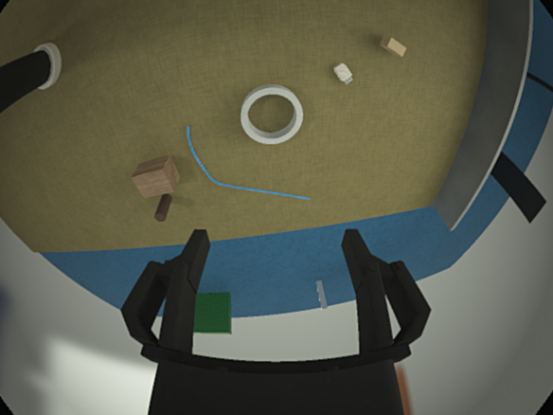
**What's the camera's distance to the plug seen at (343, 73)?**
Depth: 262 mm.

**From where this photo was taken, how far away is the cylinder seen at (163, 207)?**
381 mm or so.

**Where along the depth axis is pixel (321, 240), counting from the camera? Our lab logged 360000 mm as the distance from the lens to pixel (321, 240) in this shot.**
It looks closer to 2125 mm, so I'd double-check that 360000 mm.

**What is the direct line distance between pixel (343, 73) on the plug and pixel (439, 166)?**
Looks like 385 mm.

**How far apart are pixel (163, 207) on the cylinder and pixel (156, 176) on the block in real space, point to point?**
83 mm

